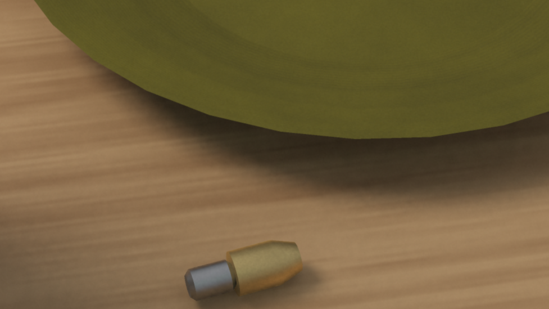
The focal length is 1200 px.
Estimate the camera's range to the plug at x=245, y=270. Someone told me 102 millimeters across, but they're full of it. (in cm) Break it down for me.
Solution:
Actual size ≈ 1.3 cm
Opposite edges: (237, 249), (249, 293)
Size in pixels = sqrt((249 - 237)^2 + (293 - 249)^2) = 46 px
Distance from the camera = focal length * actual size / size in pixels = 1200 * 1.3 / 46 = 33.9 cm
